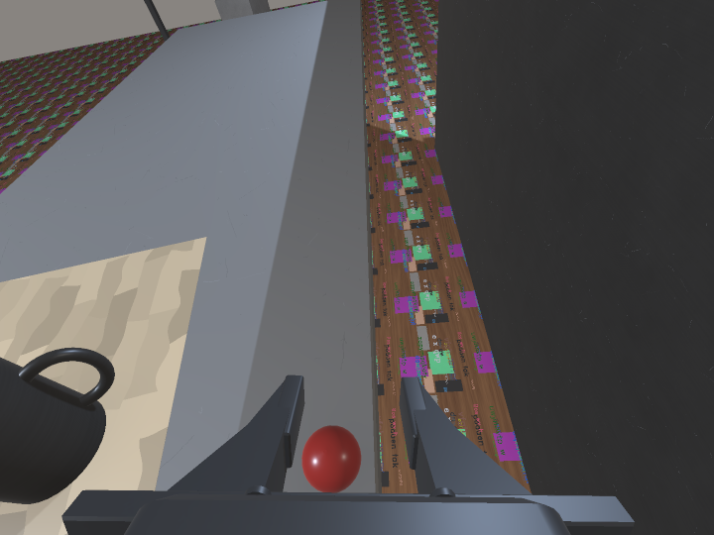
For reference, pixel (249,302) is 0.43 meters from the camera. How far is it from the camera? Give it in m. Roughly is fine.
0.43 meters
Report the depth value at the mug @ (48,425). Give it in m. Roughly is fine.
0.29 meters
